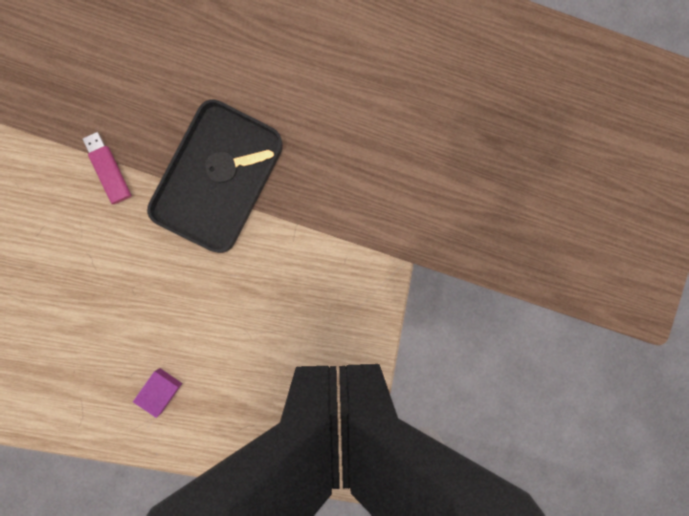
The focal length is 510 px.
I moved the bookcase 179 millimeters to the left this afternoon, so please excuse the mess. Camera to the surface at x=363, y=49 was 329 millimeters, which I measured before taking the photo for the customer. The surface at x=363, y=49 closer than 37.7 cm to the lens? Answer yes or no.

Yes.

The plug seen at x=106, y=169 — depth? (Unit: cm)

31.3 cm.

